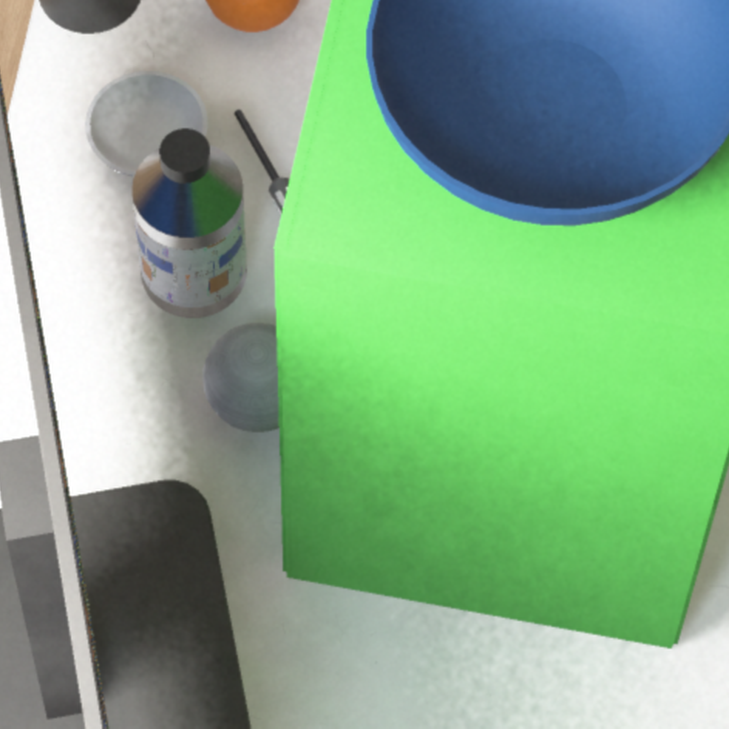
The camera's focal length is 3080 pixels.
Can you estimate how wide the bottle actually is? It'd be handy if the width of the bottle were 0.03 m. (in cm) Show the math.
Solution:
Distance from the camera ≈ 184.3 cm
Opposite edges: (136, 227), (243, 218)
Apparent span = √((243 − 136)² + (227 − 218)²) = 107 px
True span = distance from the camera × apparent span ÷ focal length = 184.3 × 107 ÷ 3080 = 6.4 cm
